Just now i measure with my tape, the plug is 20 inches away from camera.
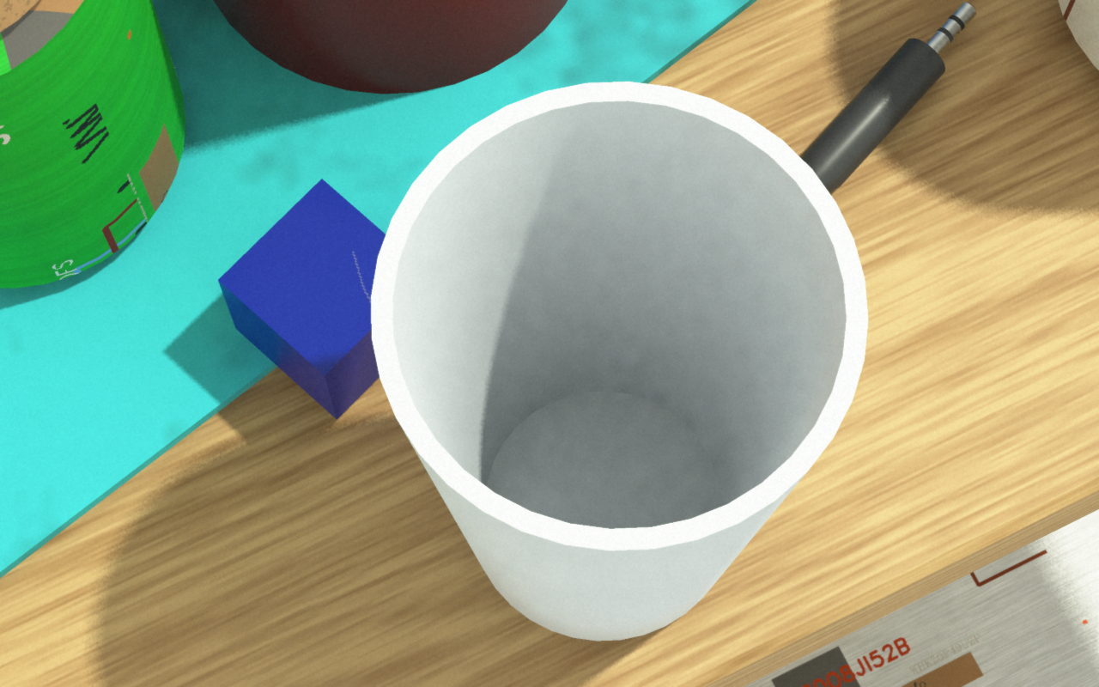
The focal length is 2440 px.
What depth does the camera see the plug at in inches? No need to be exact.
20
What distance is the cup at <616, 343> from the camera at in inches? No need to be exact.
19
